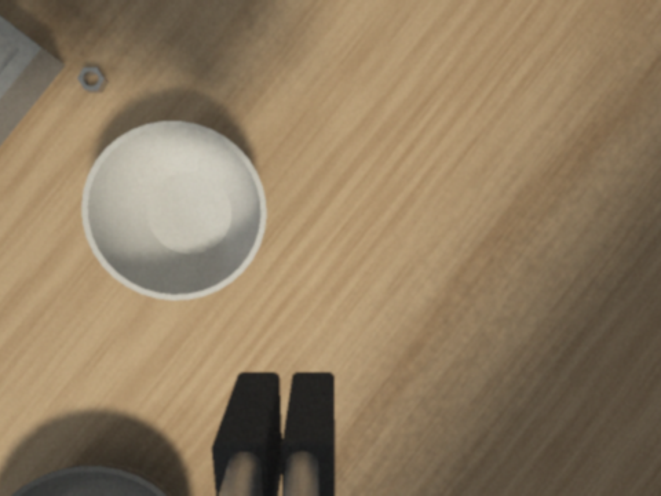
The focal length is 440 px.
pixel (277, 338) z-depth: 28.3 cm
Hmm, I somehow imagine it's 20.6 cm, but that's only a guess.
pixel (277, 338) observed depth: 28.3 cm
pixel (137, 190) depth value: 26.1 cm
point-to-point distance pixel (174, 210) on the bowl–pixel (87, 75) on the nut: 9.2 cm
